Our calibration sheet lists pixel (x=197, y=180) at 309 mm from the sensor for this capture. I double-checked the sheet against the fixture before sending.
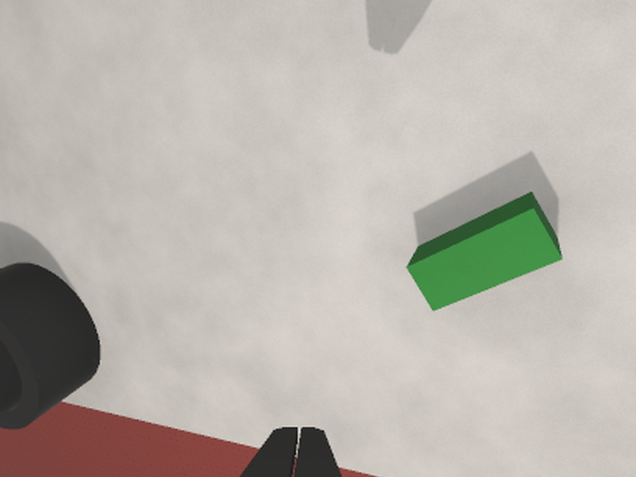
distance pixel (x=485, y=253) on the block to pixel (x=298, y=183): 120 mm
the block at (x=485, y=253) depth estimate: 217 mm
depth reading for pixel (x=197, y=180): 309 mm
